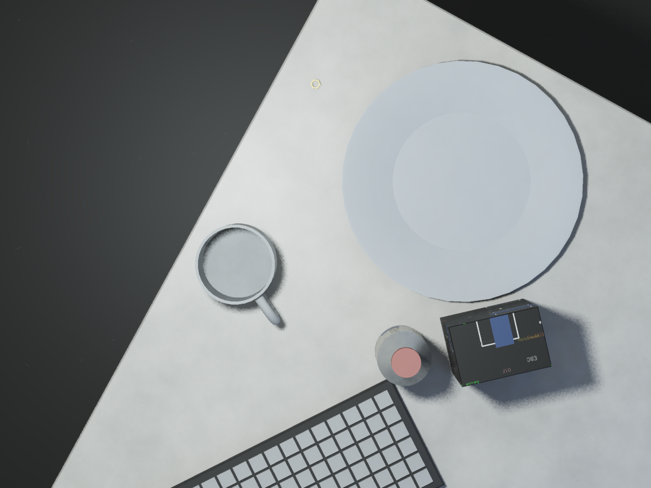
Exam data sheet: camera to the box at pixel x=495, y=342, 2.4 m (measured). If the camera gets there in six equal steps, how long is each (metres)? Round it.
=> 0.4 m
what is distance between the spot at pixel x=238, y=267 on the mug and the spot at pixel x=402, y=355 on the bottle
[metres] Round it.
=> 0.3 m
